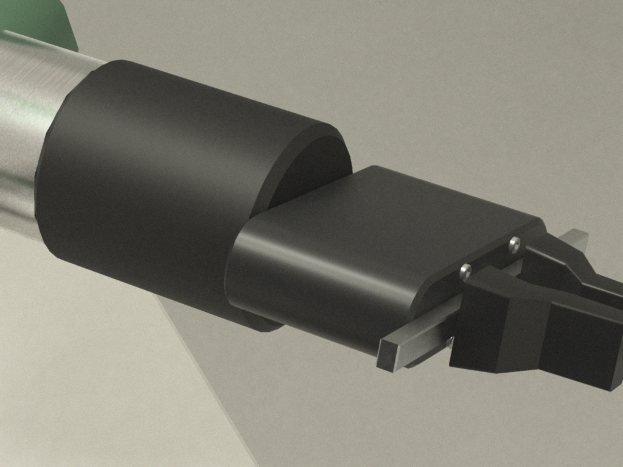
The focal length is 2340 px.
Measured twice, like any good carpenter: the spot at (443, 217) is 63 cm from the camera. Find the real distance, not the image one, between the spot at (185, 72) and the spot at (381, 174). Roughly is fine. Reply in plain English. 127 cm
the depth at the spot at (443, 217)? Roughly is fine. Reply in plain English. It's 63 cm away.
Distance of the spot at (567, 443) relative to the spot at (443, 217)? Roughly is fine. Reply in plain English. Straight line: 101 cm.
